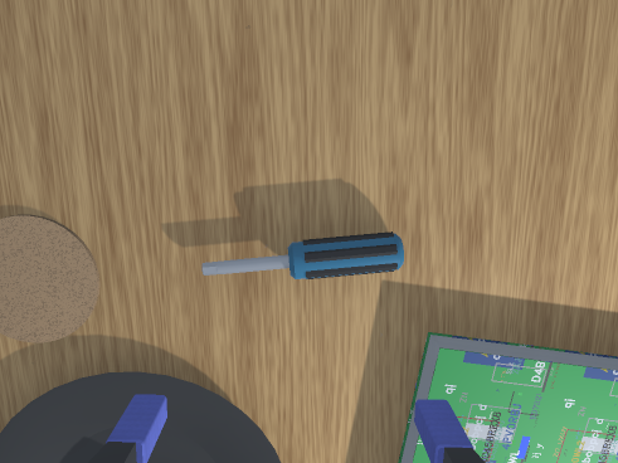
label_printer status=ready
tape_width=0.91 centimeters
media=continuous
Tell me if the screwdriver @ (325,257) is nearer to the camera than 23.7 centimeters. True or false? False.
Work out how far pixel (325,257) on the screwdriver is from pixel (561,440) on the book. About 21.6 centimeters apart.
